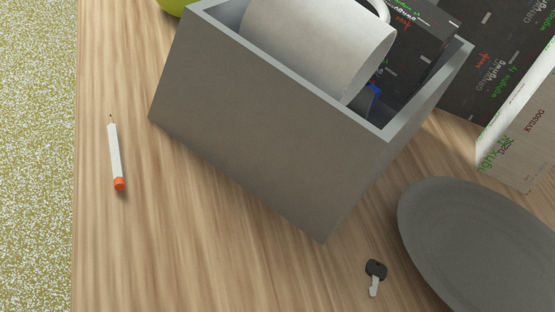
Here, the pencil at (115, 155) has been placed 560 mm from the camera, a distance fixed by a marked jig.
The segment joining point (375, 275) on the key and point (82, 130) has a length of 297 mm.
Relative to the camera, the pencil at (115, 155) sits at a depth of 560 mm.
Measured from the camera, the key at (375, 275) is 581 mm away.
